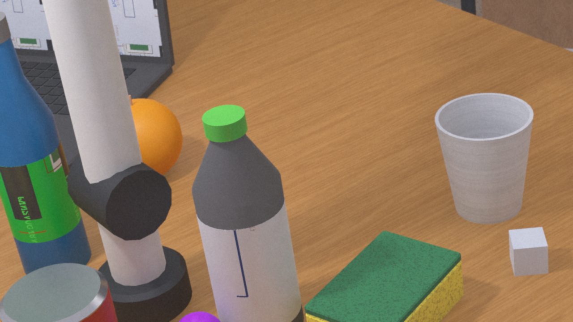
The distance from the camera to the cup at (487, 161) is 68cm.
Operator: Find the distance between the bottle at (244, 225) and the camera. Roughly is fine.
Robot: roughly 59cm
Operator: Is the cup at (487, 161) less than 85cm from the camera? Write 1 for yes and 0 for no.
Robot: 1
